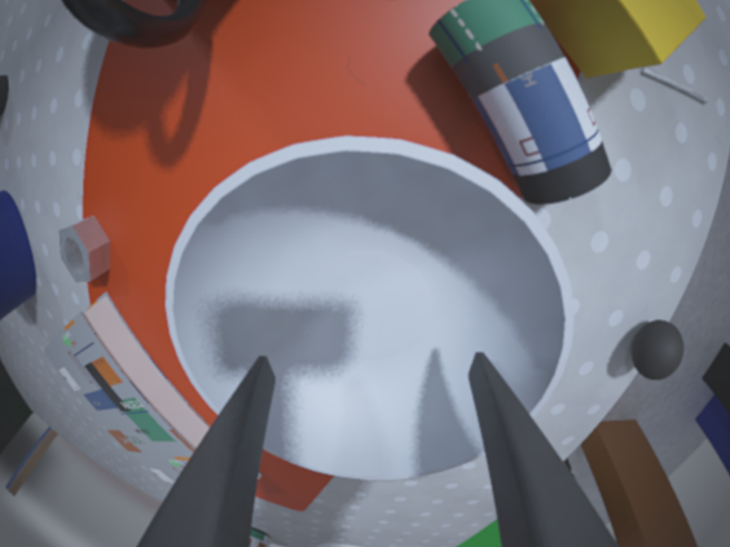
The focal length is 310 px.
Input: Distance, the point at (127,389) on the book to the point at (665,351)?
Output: It comes to 300 mm.
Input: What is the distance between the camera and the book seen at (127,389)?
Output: 141 mm, roughly.
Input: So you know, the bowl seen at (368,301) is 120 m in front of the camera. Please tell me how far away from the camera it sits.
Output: 120 m can't be right. It looks like about 120 mm.
